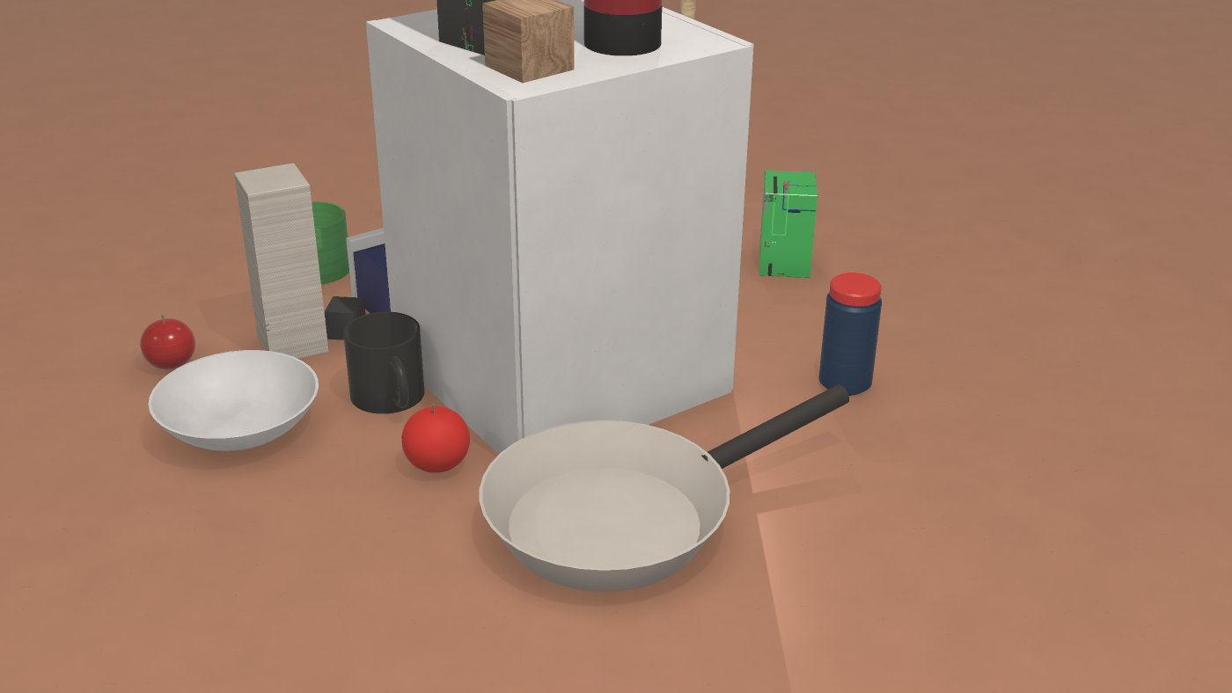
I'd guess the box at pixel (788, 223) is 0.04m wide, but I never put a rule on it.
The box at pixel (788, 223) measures 0.07m across.
